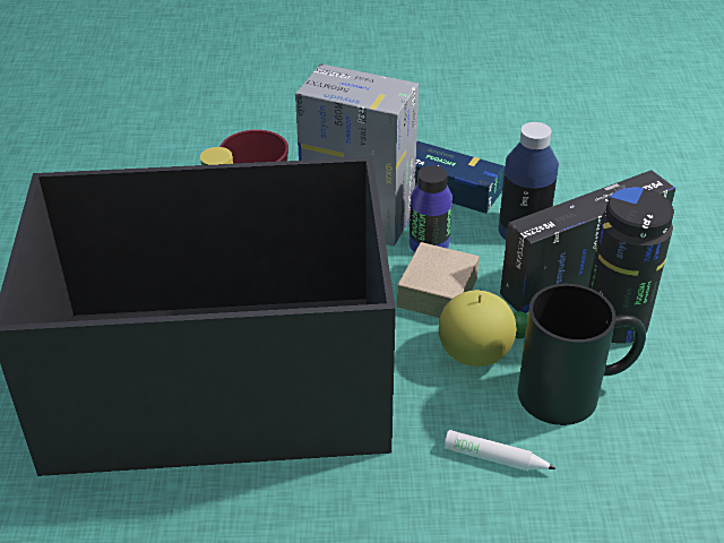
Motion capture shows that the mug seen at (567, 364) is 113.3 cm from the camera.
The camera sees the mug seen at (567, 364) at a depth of 113.3 cm.
